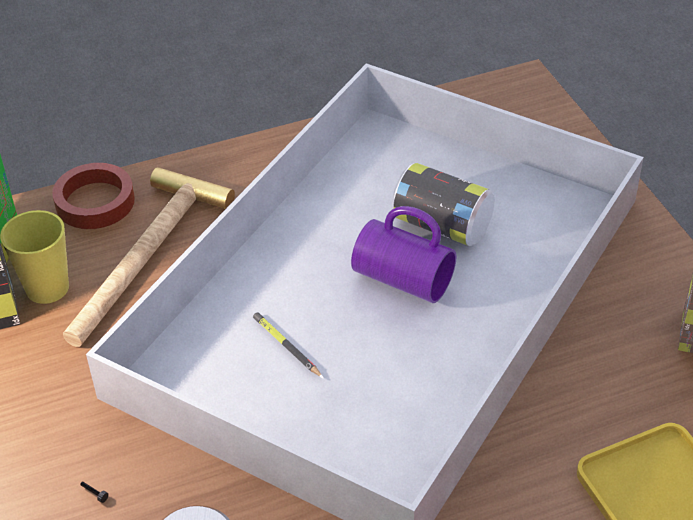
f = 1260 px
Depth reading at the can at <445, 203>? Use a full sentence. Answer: Relative to the camera, the can at <445, 203> sits at a depth of 5 feet.
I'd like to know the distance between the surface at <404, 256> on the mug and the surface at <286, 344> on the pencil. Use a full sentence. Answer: The 3D distance between the surface at <404, 256> on the mug and the surface at <286, 344> on the pencil comes to 0.6 feet.
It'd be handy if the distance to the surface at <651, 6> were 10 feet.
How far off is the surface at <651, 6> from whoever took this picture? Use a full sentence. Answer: Along the camera's viewing axis, the surface at <651, 6> is 10.1 feet out.
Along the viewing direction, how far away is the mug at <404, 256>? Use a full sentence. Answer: In camera coordinates, the mug at <404, 256> has a depth of 4.8 feet.
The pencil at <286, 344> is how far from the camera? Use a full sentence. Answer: Seen from the camera, the pencil at <286, 344> lies at a depth of 4.7 feet.
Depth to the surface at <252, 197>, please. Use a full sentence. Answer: Along the camera's viewing axis, the surface at <252, 197> is 5.1 feet out.
